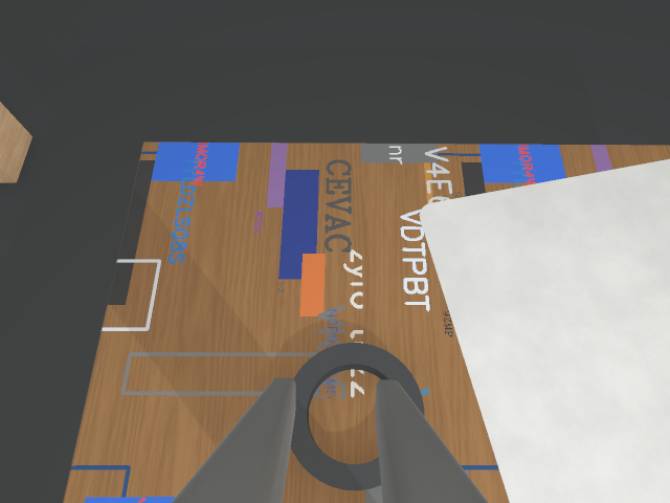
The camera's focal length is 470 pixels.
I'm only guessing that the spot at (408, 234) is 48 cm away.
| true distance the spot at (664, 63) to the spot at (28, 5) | 235 cm |
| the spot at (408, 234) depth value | 47 cm |
